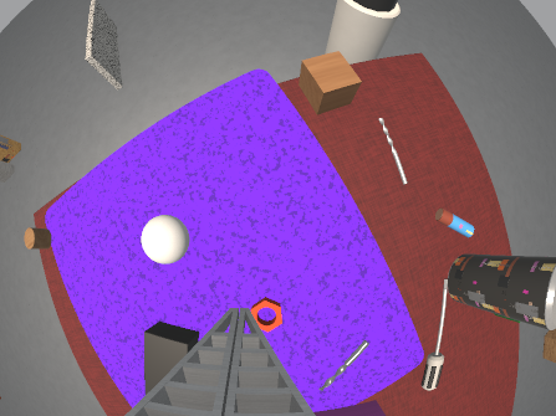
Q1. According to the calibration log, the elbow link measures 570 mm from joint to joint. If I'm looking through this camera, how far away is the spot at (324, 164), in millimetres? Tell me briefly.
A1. The depth of the spot at (324, 164) is 227 mm.

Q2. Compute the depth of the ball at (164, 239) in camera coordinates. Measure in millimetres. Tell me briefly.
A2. The camera is separated from the ball at (164, 239) by 177 mm.

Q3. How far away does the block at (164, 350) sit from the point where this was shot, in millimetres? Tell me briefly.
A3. The range from the camera to the block at (164, 350) is 172 mm.

